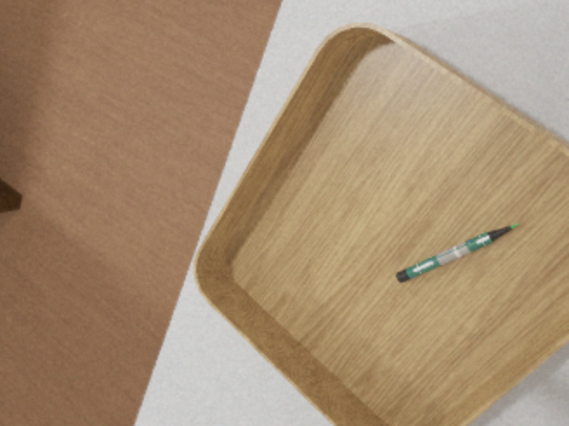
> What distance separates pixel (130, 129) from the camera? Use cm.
132.3 centimeters.
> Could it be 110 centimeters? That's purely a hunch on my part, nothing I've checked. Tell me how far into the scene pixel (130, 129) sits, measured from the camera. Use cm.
132.3 centimeters.
